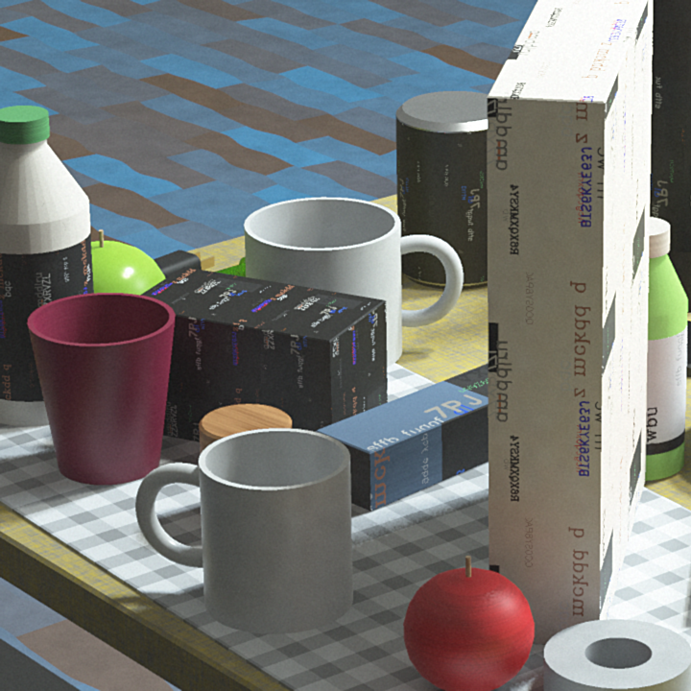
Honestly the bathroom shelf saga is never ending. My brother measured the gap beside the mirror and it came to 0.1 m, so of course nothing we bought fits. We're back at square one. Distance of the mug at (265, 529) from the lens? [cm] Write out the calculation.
Real span: about 11.0 cm
Edges: (142, 534), (352, 529)
Apparent span = sqrt((352 - 142)^2 + (534 - 529)^2) = 210 px
Focal length: about 3180 px
Depth = focal length * real span / apparent span = 3180 * 11.0 / 210 = 166.6 cm
